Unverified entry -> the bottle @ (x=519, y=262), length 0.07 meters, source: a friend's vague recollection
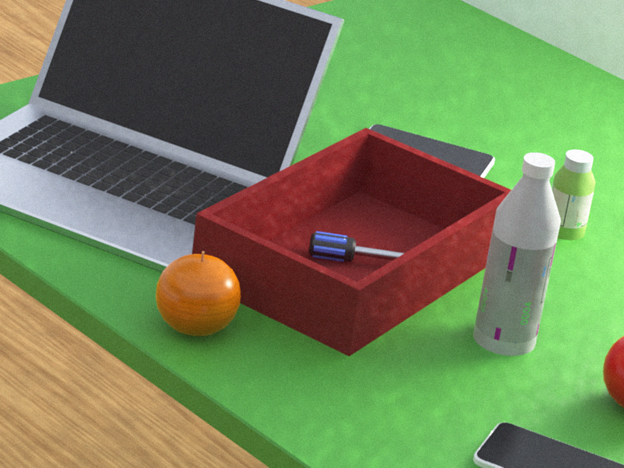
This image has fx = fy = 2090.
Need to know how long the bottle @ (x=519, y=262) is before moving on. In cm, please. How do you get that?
Distance from the camera ≈ 204.2 cm
Edge pixels: (501, 354), (540, 153)
Apparent size = √((540 - 501)² + (354 - 153)²) = 205 px
True size = distance from the camera · apparent size / focal length = 204.2 · 205 / 2090 = 20.0 cm
